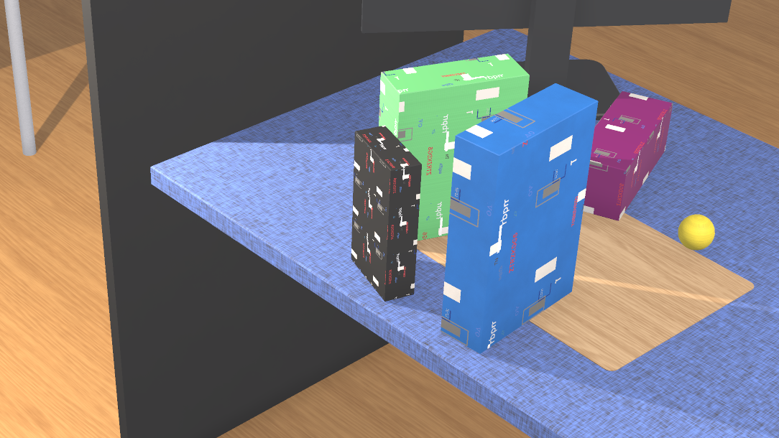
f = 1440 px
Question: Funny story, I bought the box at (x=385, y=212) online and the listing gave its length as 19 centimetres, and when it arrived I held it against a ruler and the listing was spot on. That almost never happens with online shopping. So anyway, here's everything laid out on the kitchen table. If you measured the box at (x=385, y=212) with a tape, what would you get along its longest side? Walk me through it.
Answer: Real size ≈ 19.0 cm, as given
No estimate is needed, so the answer is 19.0 cm.
